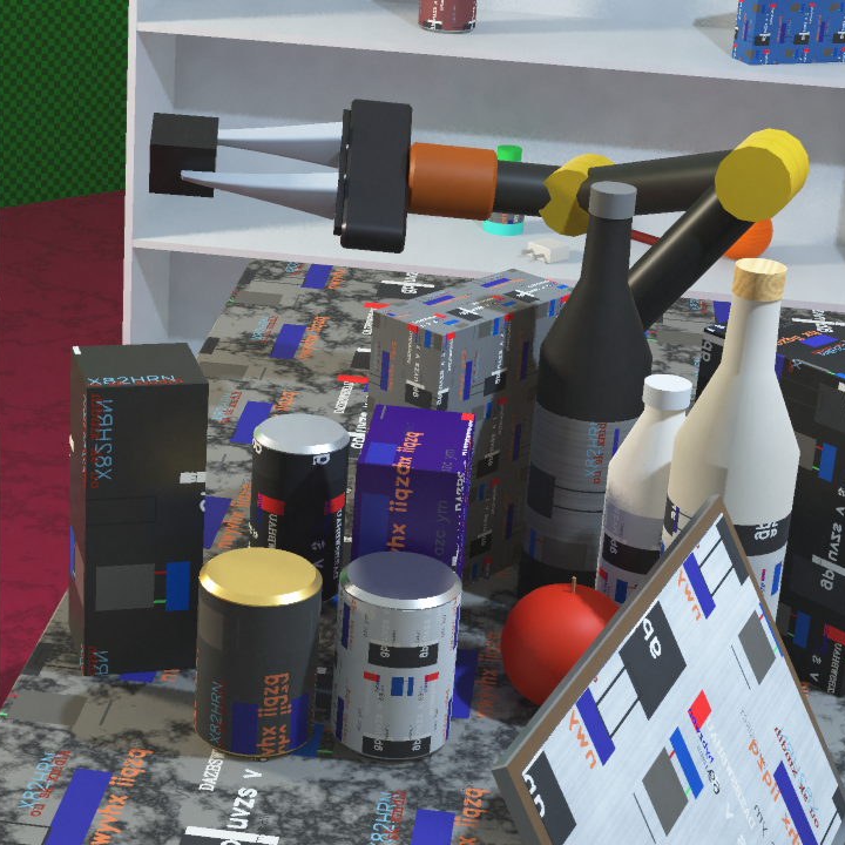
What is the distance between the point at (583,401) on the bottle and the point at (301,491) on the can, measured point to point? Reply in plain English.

The 3D distance between the point at (583,401) on the bottle and the point at (301,491) on the can comes to 0.2 meters.

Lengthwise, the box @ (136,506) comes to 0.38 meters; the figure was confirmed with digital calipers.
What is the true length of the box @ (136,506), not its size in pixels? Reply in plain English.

The longest visible dimension of the box @ (136,506) is 0.38 meters.

